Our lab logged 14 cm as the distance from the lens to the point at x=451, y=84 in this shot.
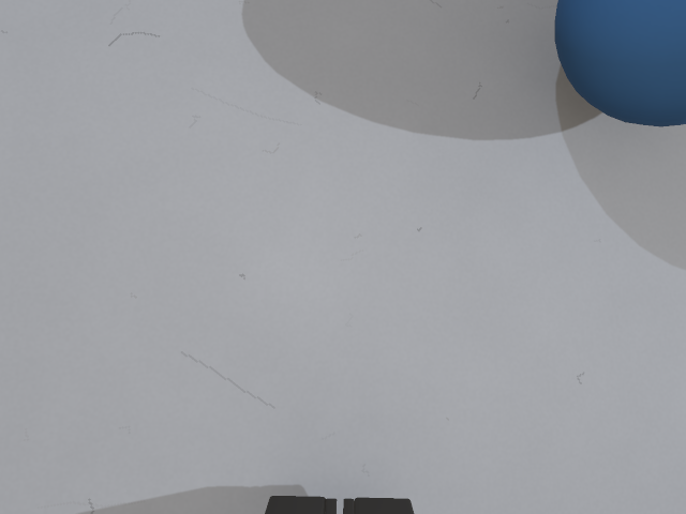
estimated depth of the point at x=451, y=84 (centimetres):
14
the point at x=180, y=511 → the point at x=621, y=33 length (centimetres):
14.4
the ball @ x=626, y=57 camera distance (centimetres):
11
